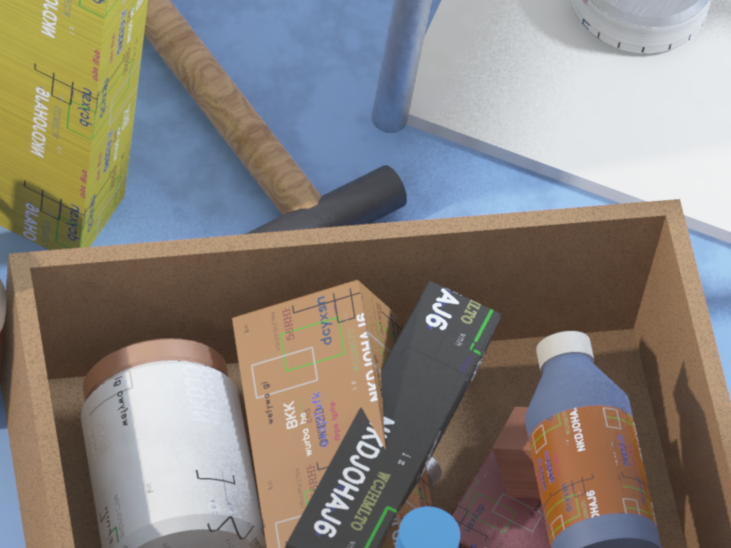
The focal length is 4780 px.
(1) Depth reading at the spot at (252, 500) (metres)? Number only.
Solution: 2.6
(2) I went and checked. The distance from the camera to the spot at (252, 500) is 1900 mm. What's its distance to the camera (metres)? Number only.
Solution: 1.9
